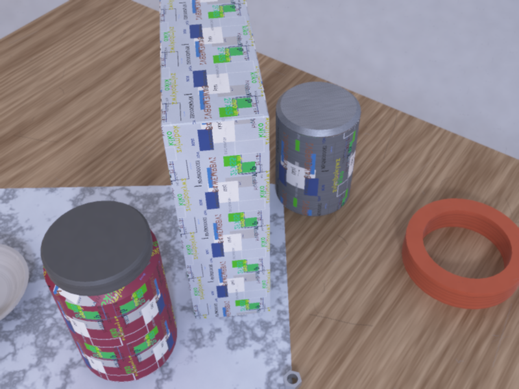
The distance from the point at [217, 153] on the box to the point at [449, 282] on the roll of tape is 25 centimetres.
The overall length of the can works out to 13 centimetres.
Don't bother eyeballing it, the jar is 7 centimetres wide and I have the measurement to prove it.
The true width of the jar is 7 centimetres.
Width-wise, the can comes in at 7 centimetres.
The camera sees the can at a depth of 49 centimetres.
